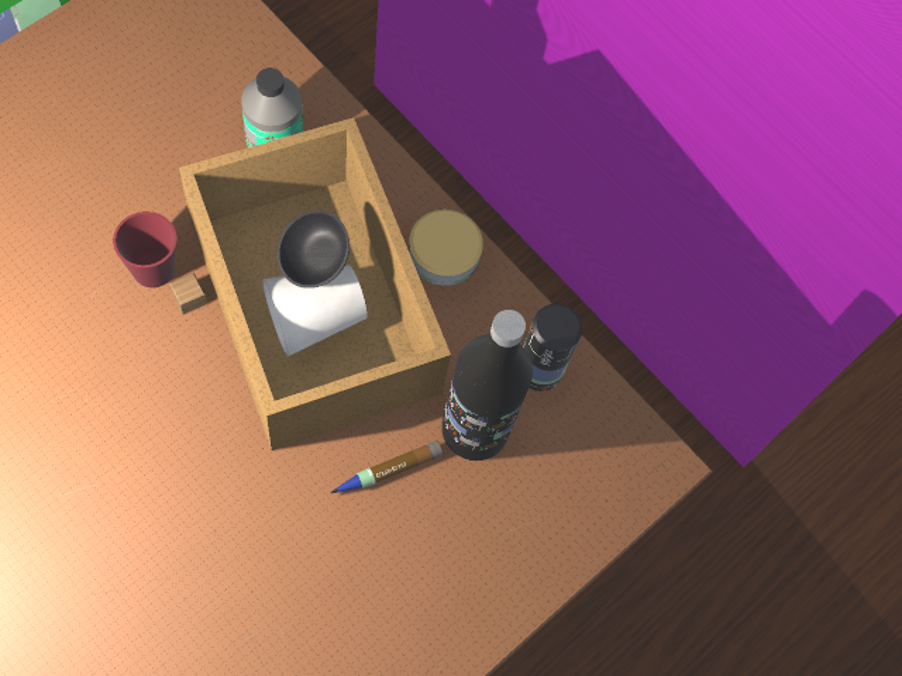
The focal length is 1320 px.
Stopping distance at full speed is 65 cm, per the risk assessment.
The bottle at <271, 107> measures 7 cm across.
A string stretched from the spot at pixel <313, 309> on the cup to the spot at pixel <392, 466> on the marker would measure 19 cm.
